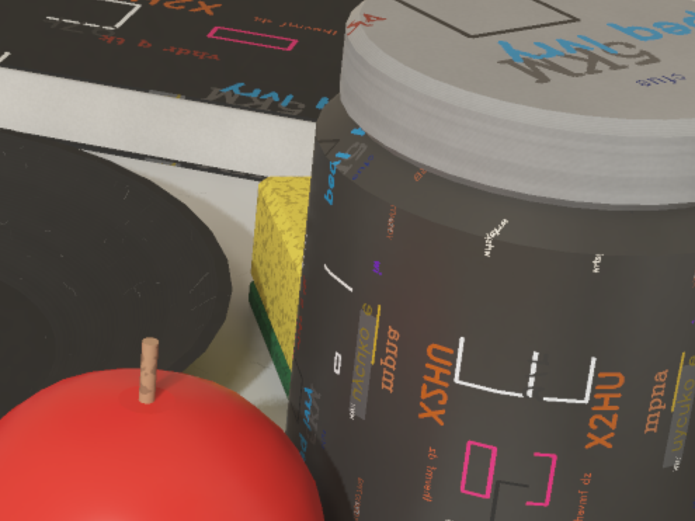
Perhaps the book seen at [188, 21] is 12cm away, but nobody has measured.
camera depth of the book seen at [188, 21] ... 58.3cm.
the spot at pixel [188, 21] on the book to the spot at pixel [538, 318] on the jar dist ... 29.3cm.
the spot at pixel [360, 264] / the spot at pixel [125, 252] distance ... 14cm.
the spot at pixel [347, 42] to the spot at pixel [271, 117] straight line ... 20.1cm.
